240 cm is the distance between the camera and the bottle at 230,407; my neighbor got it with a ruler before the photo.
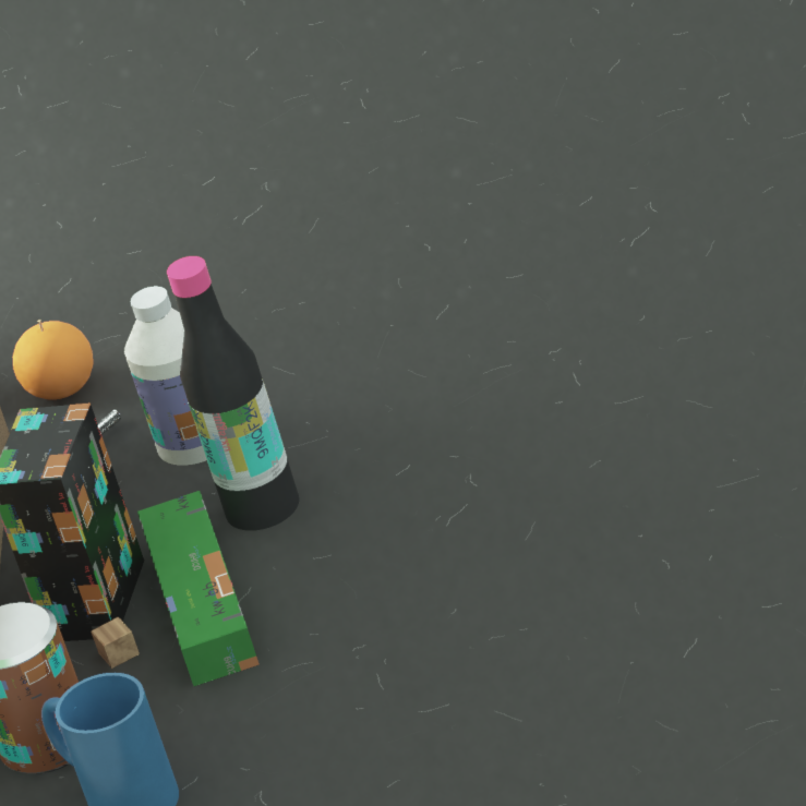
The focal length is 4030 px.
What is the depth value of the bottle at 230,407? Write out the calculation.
Distance ≈ 240.0 cm (given)
So the depth is 240.0 cm.
